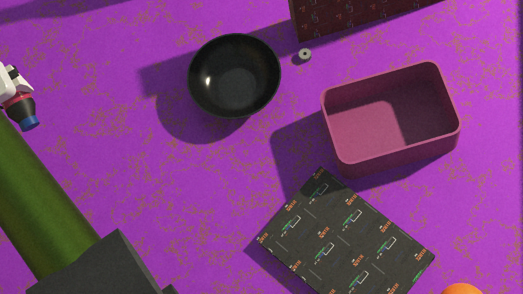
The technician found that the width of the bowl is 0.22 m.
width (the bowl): 0.22 m
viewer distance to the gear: 2.15 m
